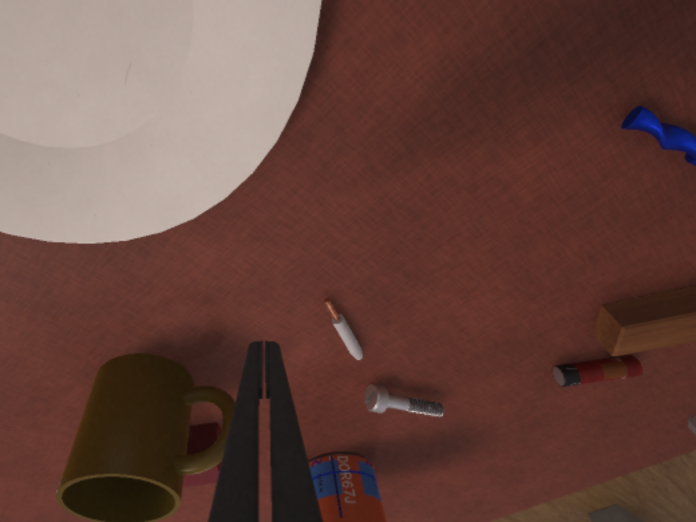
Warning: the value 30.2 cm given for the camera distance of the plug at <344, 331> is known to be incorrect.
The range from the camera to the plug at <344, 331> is 25.8 cm.
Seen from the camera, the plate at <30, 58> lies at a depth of 13.1 cm.
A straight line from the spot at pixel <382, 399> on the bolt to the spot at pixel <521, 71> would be 21.2 cm long.
